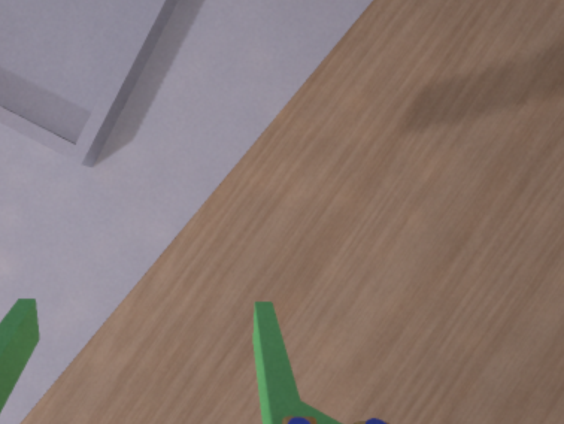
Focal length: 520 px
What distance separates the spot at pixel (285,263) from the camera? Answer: ~24.4 centimetres
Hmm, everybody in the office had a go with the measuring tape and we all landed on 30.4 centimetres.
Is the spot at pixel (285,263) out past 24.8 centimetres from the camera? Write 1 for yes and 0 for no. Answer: 1
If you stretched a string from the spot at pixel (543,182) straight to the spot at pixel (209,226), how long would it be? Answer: ~18.8 centimetres
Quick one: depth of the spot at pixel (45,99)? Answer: ~29.3 centimetres
